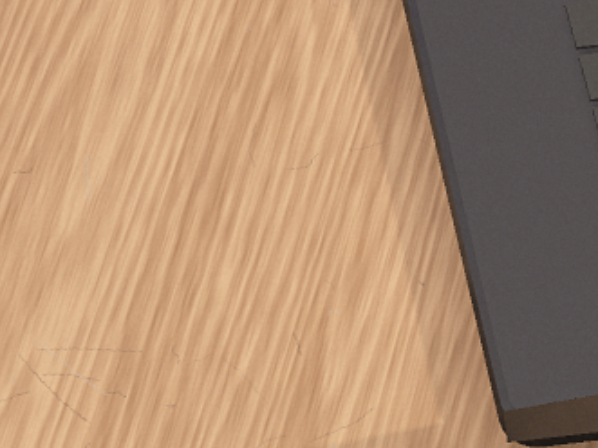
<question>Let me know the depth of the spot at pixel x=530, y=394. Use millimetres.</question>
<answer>955</answer>
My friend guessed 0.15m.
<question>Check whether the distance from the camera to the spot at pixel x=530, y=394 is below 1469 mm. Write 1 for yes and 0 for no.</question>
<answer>1</answer>
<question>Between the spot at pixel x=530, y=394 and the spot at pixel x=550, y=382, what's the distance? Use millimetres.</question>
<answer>7</answer>
